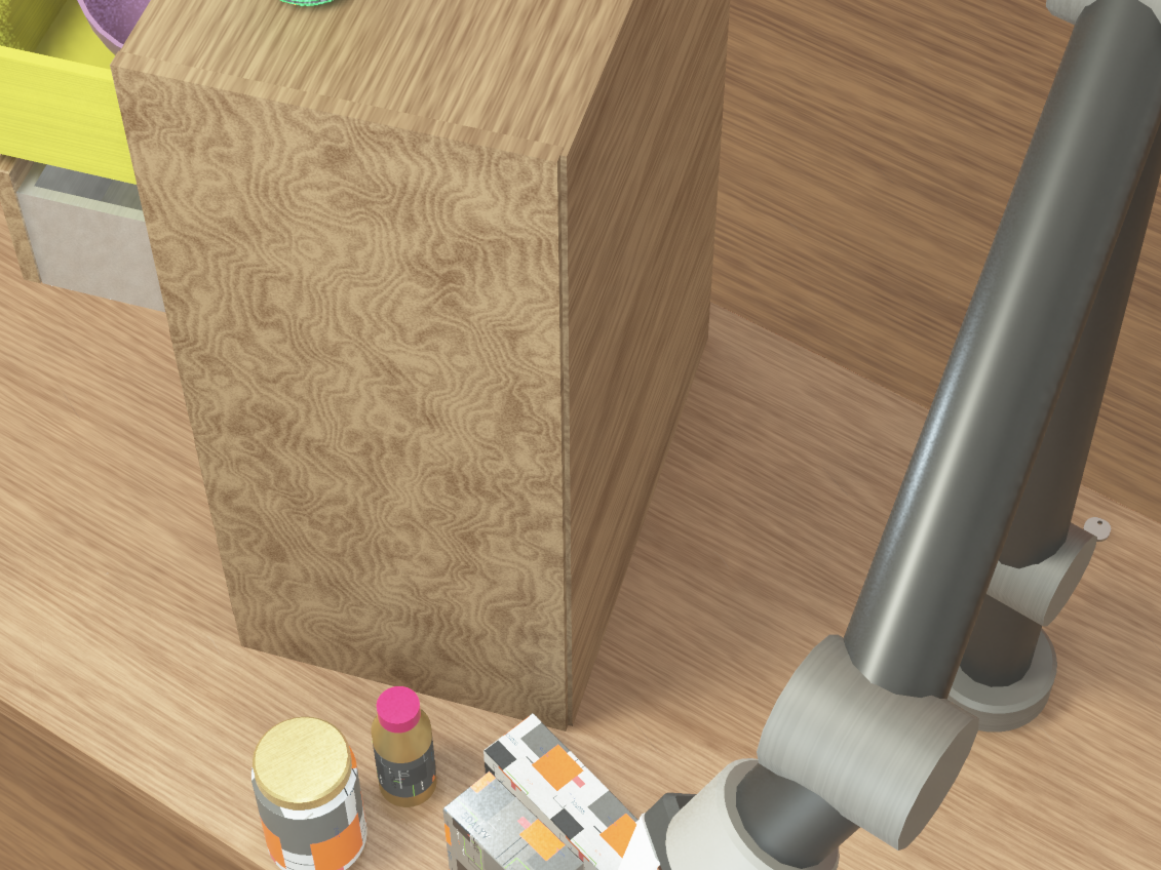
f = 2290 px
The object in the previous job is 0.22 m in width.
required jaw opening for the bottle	0.04 m.
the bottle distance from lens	1.6 m.
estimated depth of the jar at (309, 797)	1.53 m.
